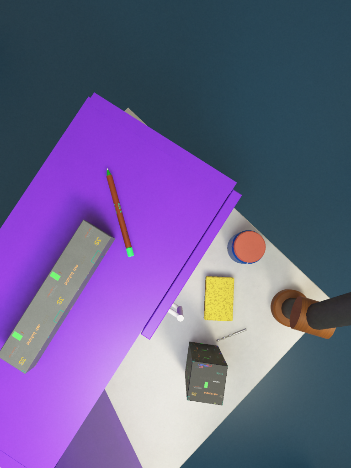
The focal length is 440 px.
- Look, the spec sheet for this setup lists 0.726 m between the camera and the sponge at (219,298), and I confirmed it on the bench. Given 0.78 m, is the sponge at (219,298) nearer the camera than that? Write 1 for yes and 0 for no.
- 1
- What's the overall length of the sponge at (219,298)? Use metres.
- 0.071 m
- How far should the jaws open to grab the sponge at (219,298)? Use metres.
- 0.046 m
